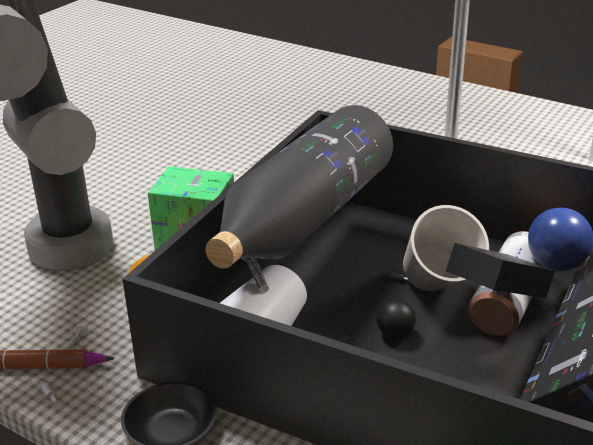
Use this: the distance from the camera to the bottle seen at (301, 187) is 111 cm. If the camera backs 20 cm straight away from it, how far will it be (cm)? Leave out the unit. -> 131
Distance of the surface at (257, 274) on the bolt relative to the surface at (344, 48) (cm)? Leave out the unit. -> 403
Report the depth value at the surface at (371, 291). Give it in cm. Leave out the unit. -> 127
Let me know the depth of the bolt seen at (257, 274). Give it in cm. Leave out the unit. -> 112
